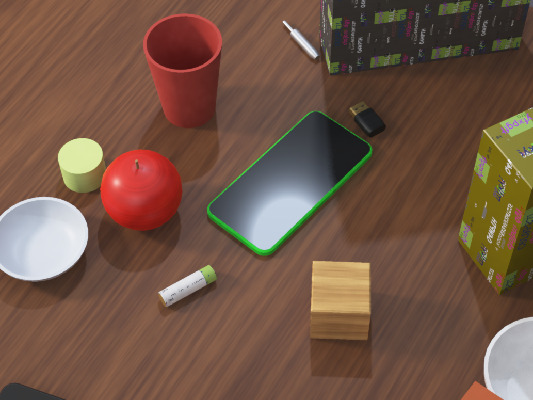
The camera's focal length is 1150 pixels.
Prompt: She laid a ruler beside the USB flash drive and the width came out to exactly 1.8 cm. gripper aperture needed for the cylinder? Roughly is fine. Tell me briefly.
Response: Around 4 cm across.

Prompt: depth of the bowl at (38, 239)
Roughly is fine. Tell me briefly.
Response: It's about 101 cm away.

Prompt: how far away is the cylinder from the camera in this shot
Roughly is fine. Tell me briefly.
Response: Approximately 102 cm.

